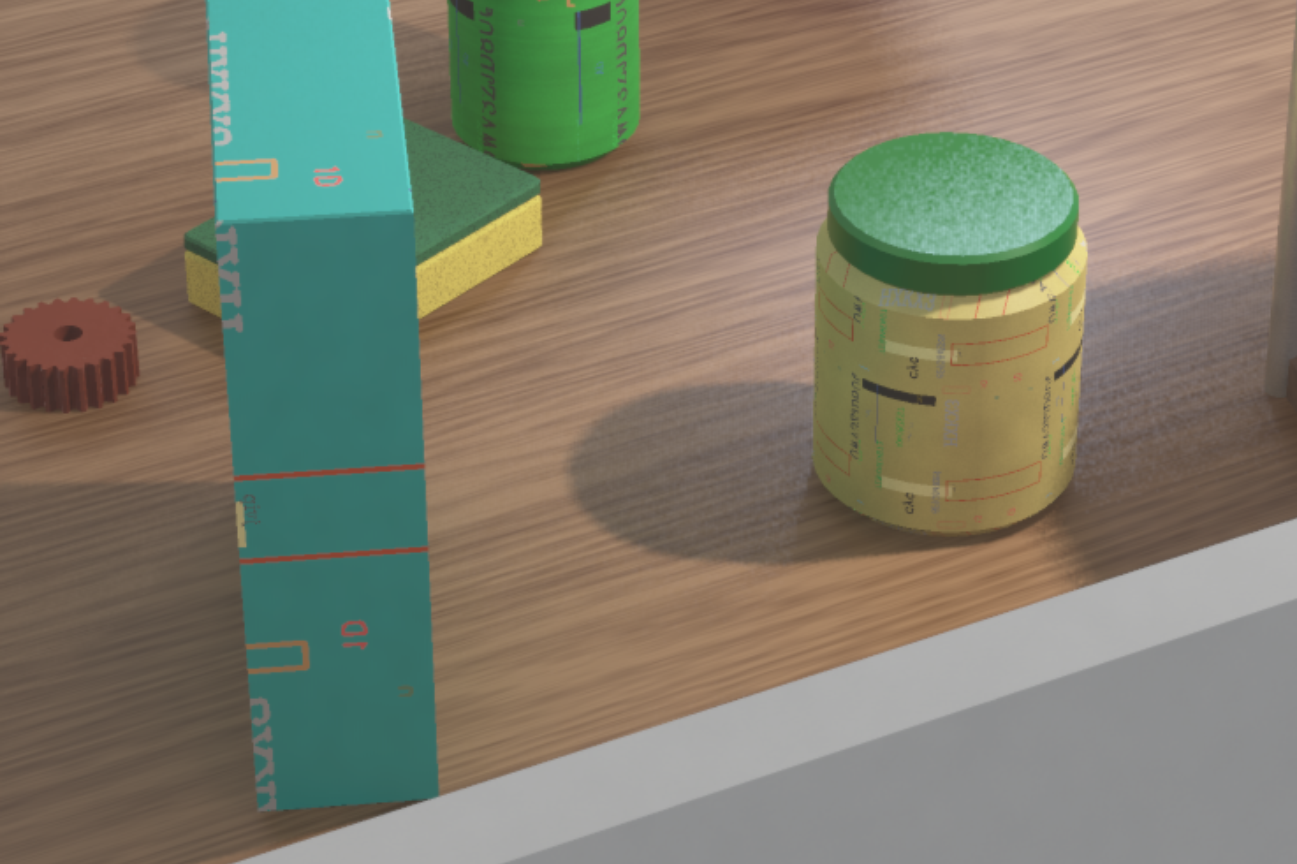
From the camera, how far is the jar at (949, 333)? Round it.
1.4 m
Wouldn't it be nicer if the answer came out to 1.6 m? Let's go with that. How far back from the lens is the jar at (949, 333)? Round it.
1.4 m
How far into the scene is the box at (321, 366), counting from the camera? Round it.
1.2 m
